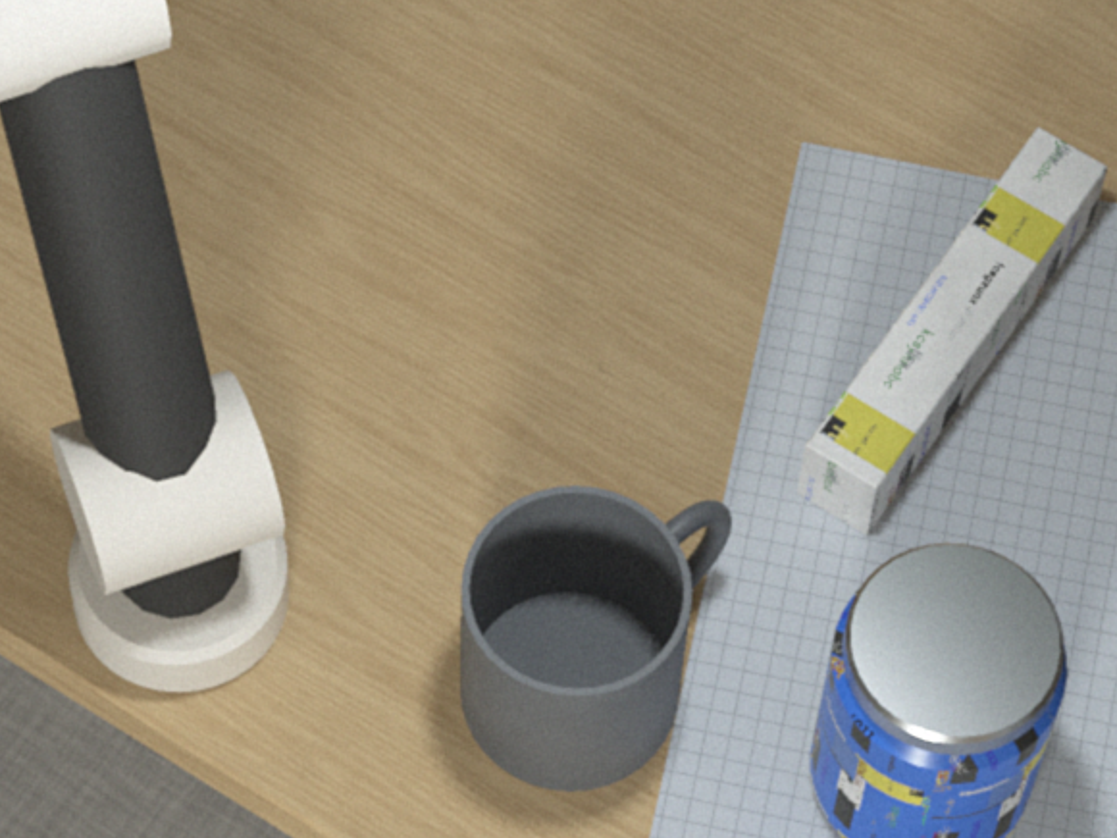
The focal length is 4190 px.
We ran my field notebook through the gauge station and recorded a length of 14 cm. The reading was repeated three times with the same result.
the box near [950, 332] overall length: 19 cm
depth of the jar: 155 cm
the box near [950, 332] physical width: 4 cm
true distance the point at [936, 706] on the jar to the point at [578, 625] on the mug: 20 cm
